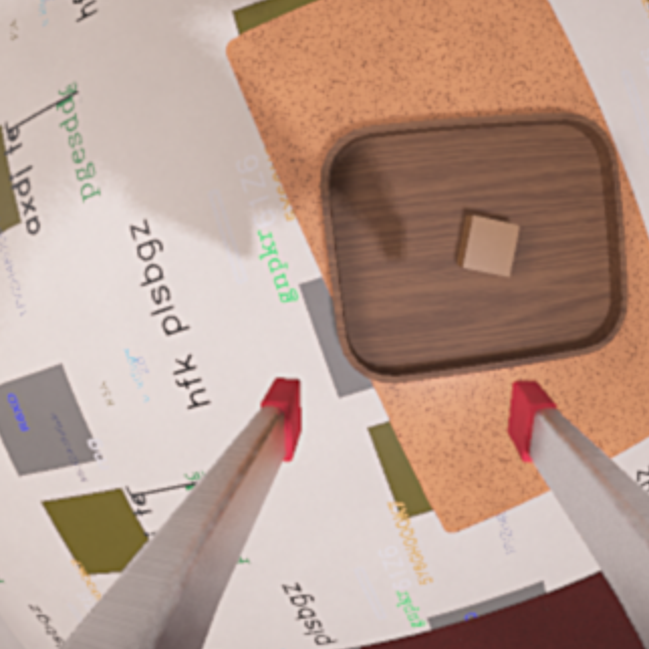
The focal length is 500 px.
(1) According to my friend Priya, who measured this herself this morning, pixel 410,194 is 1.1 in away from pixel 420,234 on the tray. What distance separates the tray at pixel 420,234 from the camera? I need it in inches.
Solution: about 12.7 in
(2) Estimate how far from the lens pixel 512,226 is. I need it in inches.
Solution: about 11.6 in
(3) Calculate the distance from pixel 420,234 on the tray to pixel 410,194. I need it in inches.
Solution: 1.1 in
